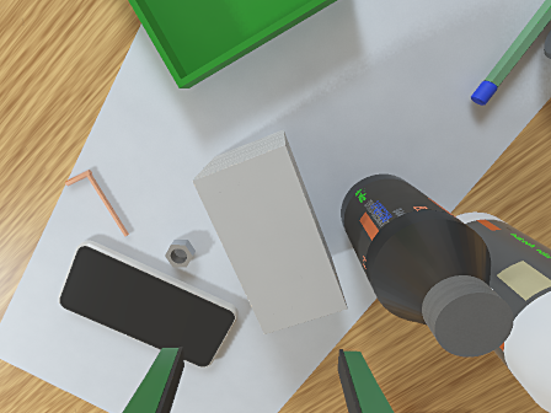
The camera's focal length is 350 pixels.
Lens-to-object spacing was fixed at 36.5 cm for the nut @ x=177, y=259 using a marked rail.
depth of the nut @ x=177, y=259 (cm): 36.5
